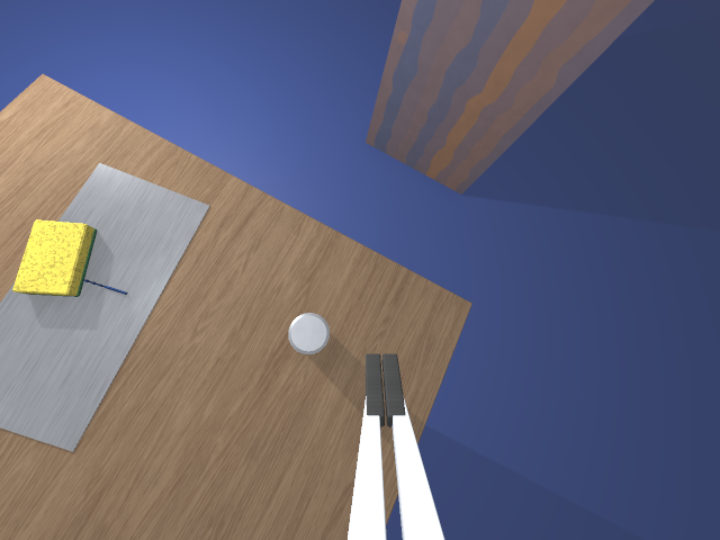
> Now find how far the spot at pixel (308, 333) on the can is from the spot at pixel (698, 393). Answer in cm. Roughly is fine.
approximately 212 centimeters
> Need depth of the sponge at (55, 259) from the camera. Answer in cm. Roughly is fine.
approximately 46 centimeters
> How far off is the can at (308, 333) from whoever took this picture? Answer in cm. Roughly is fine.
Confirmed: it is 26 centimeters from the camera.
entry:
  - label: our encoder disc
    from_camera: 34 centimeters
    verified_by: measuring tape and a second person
26 centimeters
